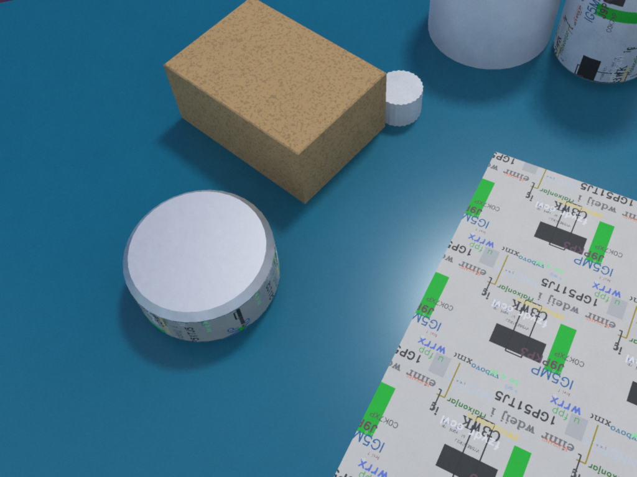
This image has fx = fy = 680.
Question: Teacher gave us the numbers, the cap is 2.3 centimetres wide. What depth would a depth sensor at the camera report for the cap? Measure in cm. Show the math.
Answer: Actual size = 2.3 cm (given)
Edge pixels: (385, 98), (422, 99)
Apparent size = sqrt((422 - 385)**2 + (99 - 98)**2) = 37 px
Depth = focal length * actual size / apparent size = 680 * 2.3 / 37 = 42.3 cm
